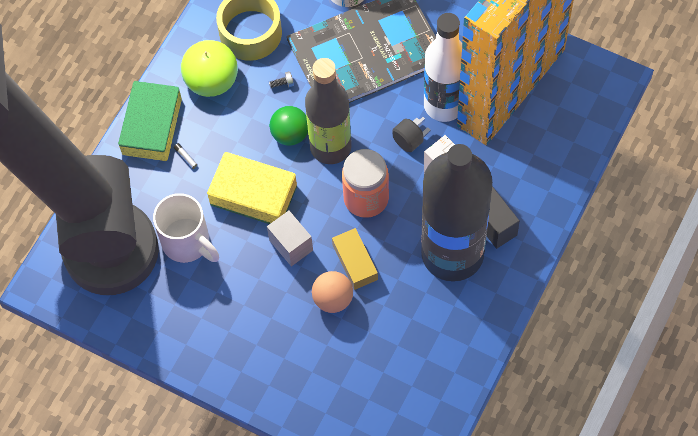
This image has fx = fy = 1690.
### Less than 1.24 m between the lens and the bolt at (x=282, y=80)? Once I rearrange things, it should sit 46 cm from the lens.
No

